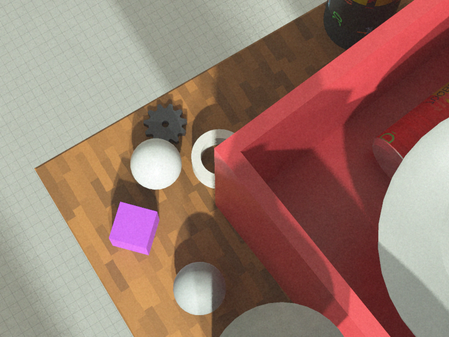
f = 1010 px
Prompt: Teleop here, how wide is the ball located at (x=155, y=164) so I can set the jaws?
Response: 4.2 centimetres

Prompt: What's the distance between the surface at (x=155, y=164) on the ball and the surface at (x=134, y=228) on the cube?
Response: 5.5 centimetres

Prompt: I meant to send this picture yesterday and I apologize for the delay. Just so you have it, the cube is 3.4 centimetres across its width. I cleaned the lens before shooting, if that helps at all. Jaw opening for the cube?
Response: 3.4 centimetres

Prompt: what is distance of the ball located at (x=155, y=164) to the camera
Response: 82 centimetres

